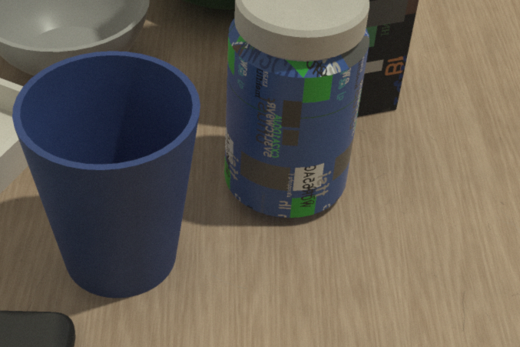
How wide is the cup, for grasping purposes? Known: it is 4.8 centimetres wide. 4.8 centimetres
